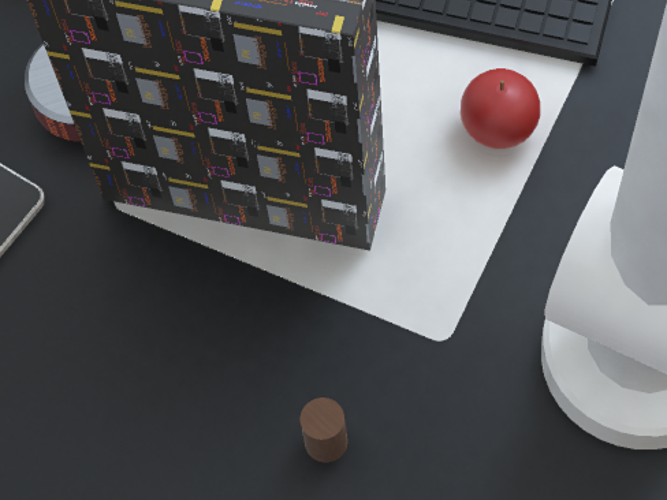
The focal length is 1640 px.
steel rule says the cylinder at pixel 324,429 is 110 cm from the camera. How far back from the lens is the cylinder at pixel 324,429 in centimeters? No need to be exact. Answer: 110
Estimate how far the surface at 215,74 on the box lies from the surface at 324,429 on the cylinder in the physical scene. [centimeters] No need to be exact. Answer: 25
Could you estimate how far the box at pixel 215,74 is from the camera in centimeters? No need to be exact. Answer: 103
